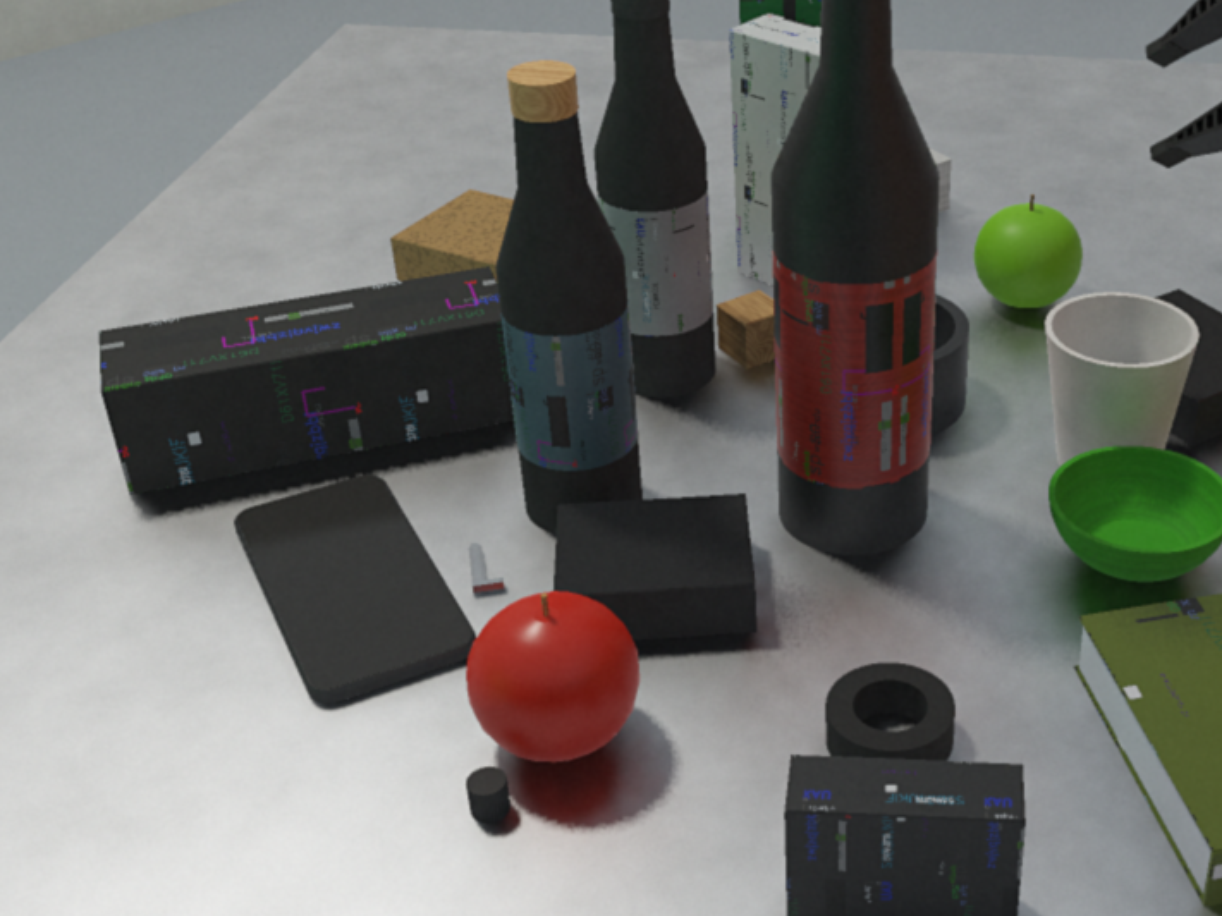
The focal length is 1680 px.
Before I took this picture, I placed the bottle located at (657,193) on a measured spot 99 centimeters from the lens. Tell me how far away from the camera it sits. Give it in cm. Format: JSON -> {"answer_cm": 99}
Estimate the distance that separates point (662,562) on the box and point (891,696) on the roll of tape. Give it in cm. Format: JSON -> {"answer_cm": 14}
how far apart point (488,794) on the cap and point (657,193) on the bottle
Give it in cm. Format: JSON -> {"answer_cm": 39}
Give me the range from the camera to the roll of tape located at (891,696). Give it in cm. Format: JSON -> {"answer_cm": 82}
